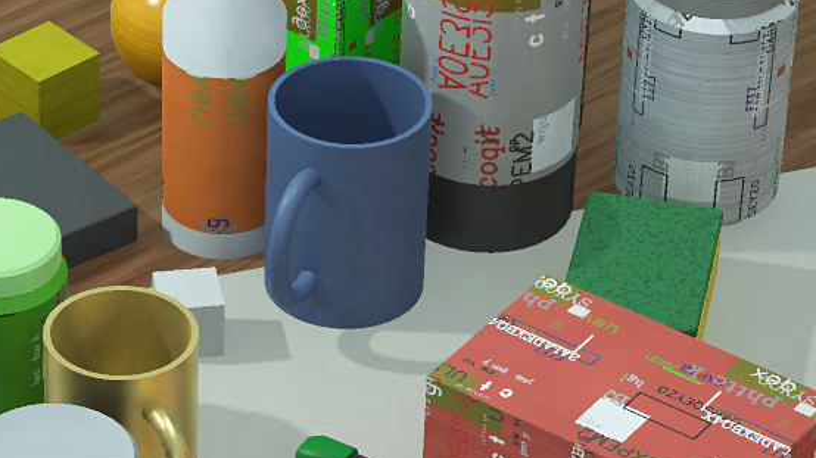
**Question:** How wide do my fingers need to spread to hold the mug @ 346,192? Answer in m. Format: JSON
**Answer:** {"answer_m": 0.07}

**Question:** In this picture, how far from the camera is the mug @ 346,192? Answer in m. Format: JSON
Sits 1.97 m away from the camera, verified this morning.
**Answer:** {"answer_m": 1.97}

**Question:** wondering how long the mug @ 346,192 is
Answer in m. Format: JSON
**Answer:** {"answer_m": 0.14}

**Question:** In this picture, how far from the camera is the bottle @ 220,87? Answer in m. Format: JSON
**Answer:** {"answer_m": 2.01}

